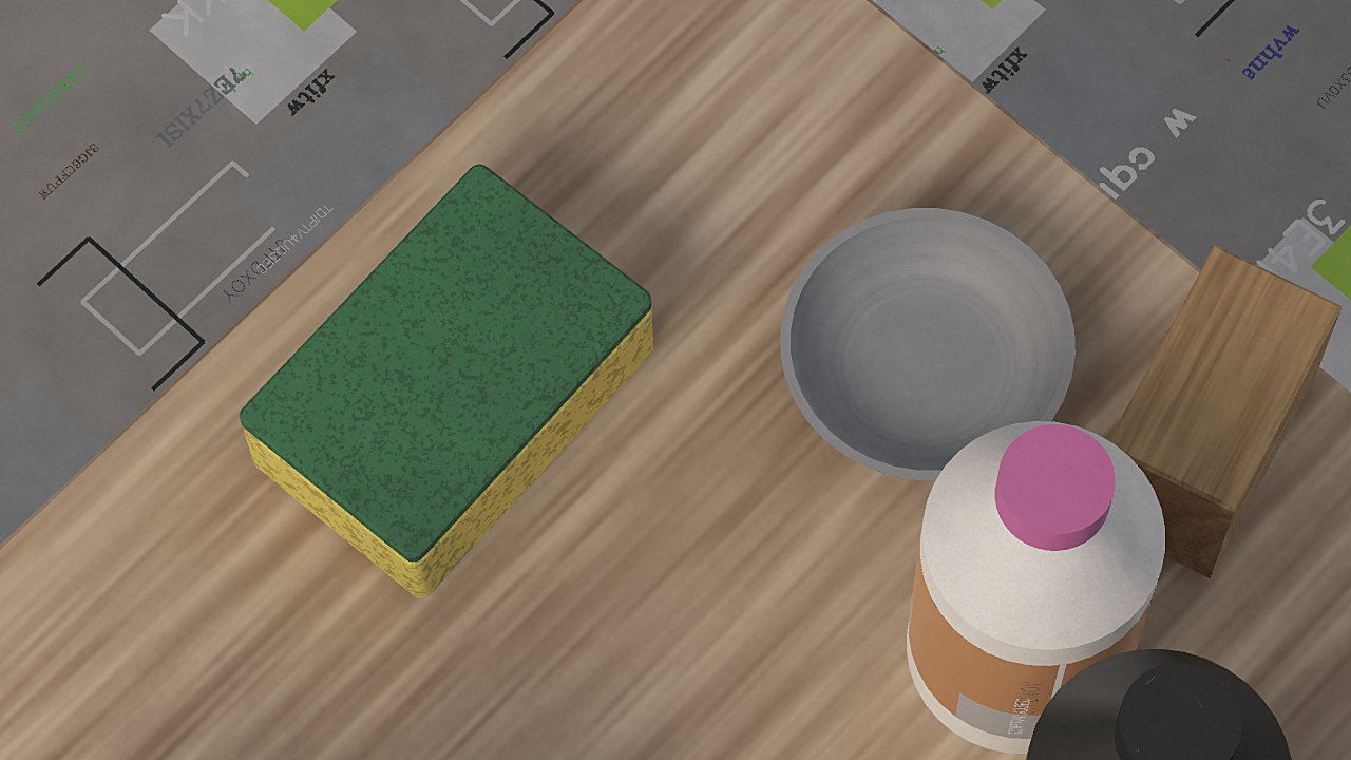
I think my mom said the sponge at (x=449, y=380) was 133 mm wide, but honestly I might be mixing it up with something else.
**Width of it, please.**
76 mm

